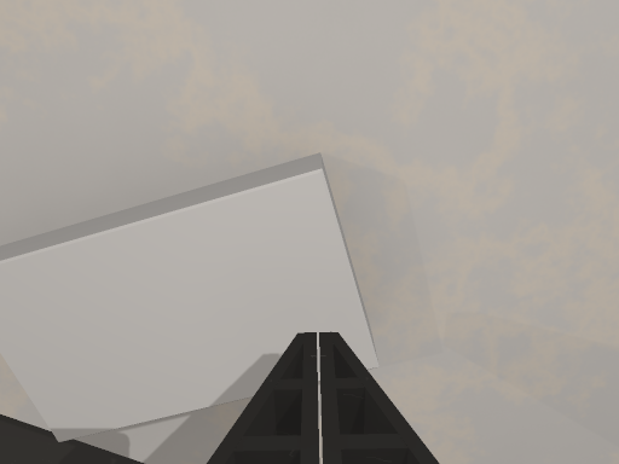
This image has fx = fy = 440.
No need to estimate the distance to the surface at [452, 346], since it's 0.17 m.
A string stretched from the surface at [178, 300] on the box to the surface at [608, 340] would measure 0.16 m.
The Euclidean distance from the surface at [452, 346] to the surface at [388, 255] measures 0.05 m.
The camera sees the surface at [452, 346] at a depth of 0.17 m.
